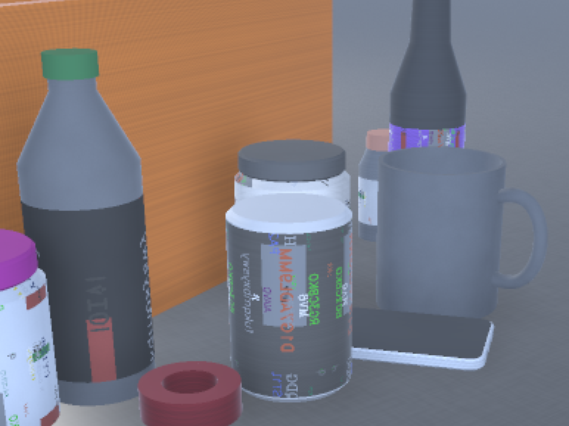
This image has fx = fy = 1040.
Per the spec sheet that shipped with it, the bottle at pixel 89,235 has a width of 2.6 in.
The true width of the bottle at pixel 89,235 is 2.6 in.
